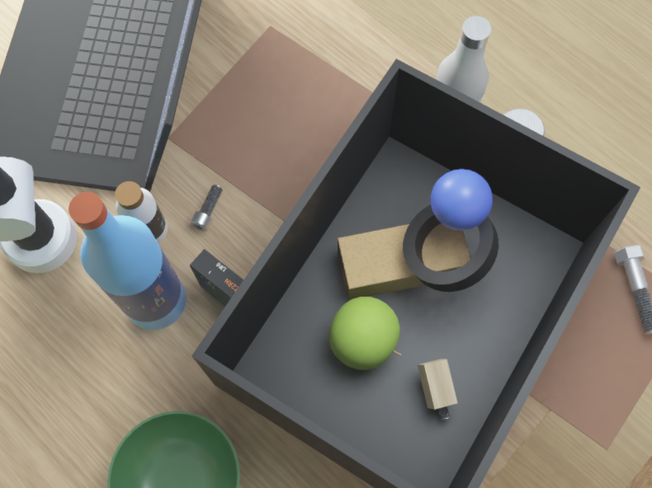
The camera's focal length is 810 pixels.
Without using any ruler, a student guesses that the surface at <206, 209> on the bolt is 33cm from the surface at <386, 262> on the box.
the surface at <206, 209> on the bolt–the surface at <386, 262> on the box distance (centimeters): 24
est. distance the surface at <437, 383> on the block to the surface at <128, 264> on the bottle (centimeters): 37
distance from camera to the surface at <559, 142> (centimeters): 187
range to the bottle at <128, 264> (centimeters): 79
